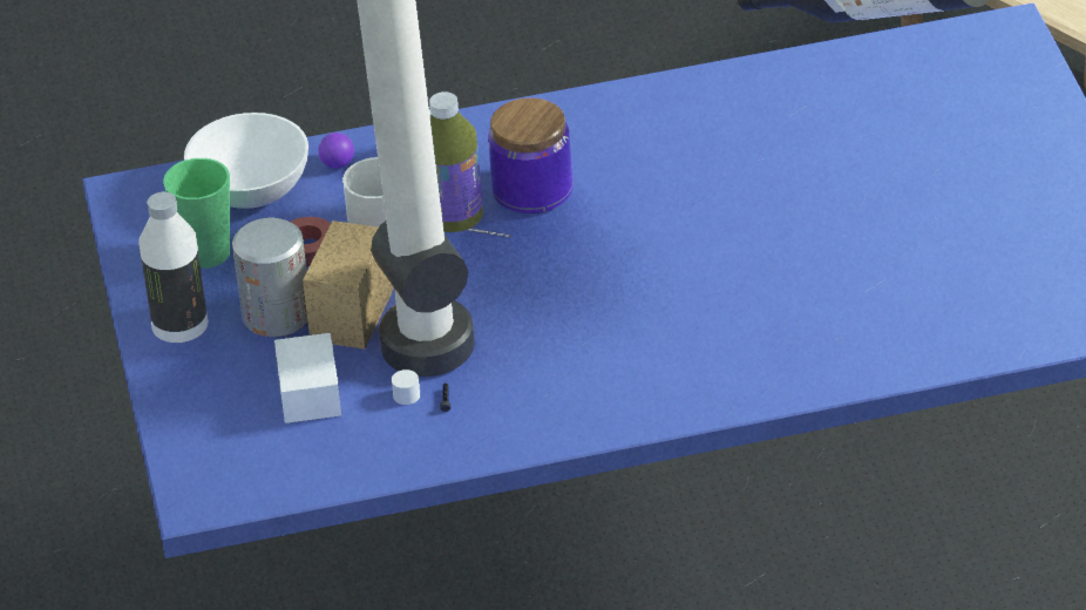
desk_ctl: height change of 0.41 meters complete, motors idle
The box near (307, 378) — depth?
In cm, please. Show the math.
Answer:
True span ~ 9.0 cm
Edge pixels: (302, 337), (313, 419)
Span in pixels = sqrt((313 - 302)**2 + (419 - 337)**2) = 83 px
Focal length ~ 4220 px
Distance from the camera = focal length * true span / span in pixels = 4220 * 9.0 / 83 = 457.6 cm
